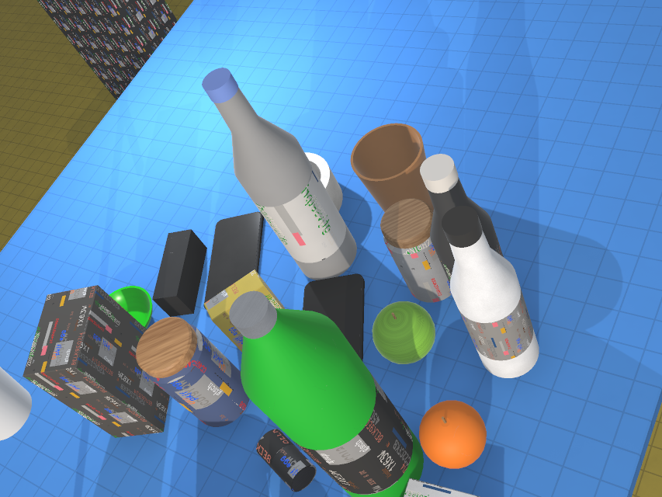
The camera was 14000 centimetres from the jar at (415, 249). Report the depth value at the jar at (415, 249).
It looks closer to 77.5 centimetres, so I'd double-check that 14000 centimetres.
